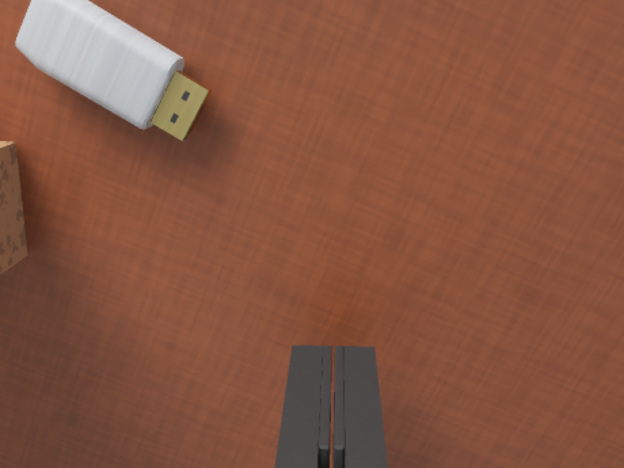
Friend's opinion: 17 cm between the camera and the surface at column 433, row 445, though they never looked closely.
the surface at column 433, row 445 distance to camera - 18 cm
